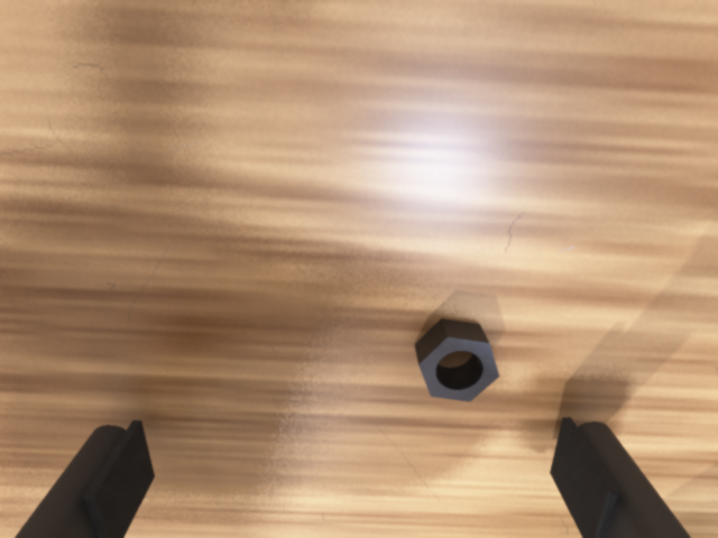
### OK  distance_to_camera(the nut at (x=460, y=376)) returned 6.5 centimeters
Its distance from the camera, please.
6.5 centimeters.

